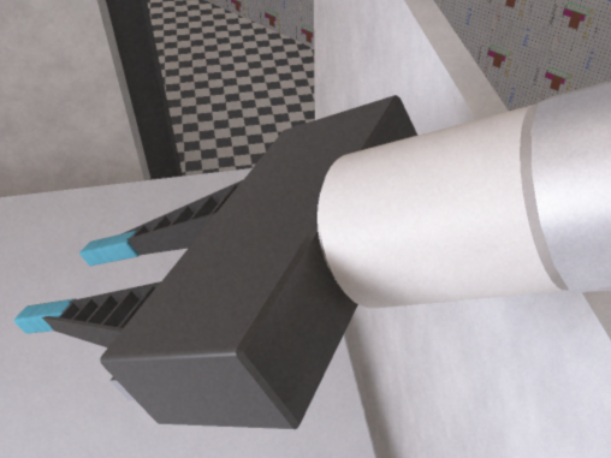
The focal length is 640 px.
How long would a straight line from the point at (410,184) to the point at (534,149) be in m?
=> 0.033
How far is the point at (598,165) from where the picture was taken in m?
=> 0.136
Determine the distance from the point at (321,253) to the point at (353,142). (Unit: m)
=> 0.054
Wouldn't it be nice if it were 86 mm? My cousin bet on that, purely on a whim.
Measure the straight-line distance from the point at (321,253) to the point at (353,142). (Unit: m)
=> 0.054
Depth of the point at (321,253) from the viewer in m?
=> 0.186
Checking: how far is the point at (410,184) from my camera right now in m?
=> 0.166
